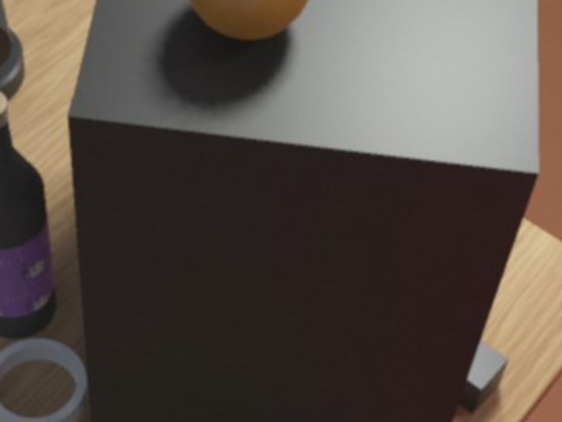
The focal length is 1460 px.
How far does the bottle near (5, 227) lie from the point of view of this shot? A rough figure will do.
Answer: Along the camera's viewing axis, the bottle near (5, 227) is 125 cm out.
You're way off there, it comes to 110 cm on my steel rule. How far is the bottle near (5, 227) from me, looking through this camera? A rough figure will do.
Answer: Seen from the camera, the bottle near (5, 227) lies at a depth of 110 cm.
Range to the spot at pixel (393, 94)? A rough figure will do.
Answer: The distance between the lens and the spot at pixel (393, 94) is 83 cm.
